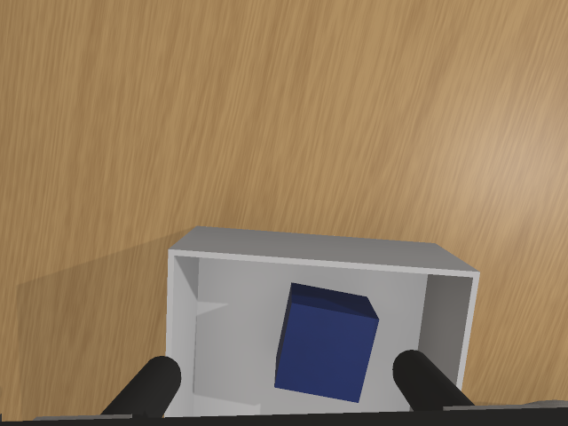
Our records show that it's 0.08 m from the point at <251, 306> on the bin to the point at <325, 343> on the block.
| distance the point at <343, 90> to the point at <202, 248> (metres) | 0.176 |
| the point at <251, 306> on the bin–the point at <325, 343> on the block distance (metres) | 0.08 |
